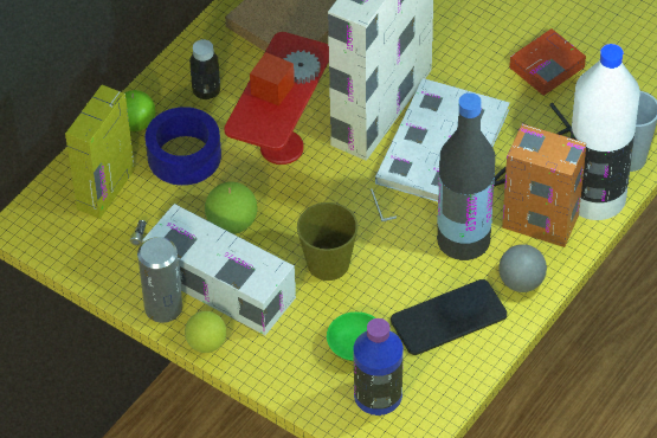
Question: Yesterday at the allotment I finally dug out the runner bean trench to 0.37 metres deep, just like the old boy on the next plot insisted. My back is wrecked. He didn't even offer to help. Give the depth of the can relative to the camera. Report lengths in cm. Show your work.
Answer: Physical size ≈ 5.1 cm
Edge pixels: (141, 282), (179, 277)
Size in pixels = √((179 − 141)² + (282 − 277)²) = 38 px
Focal length ≈ 2450 px
Distance = focal length × physical size / size in pixels = 2450 × 5.1 / 38 = 328.8 cm
